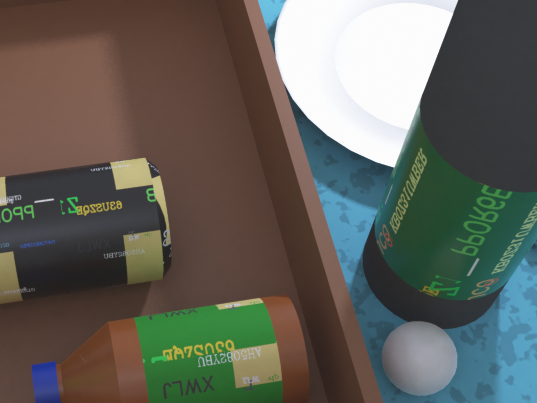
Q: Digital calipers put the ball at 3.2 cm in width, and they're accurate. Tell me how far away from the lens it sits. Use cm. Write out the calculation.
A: Actual size = 3.2 cm (given)
Endpoints: (382, 358), (456, 358)
Apparent size = 456 - 382 = 74 px
Focal length ≈ 960 px
Distance from the camera = focal length · actual size / apparent size = 960 · 3.2 / 74 = 41.5 cm
